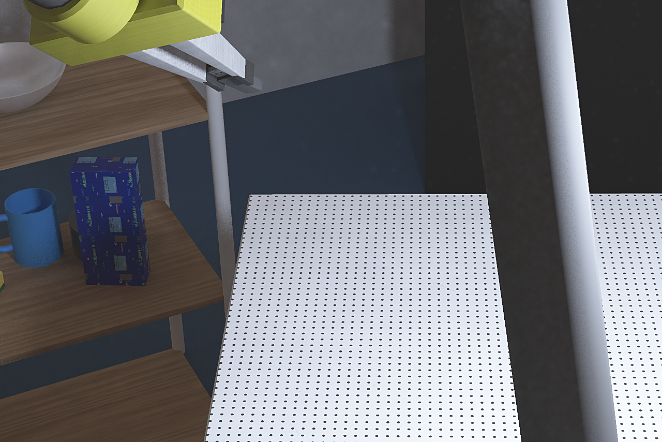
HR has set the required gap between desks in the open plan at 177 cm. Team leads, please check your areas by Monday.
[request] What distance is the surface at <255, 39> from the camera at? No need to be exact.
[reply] 308 cm.
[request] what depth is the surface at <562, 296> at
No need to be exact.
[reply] 84 cm.
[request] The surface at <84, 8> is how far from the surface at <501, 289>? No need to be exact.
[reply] 35 cm.
